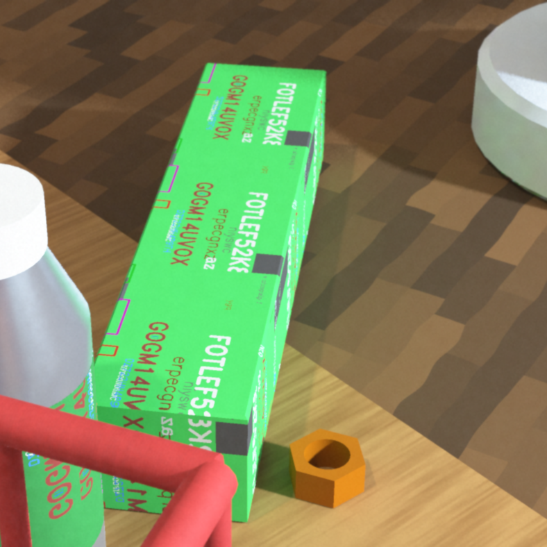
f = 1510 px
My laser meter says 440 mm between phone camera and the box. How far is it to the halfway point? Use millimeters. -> 220 mm
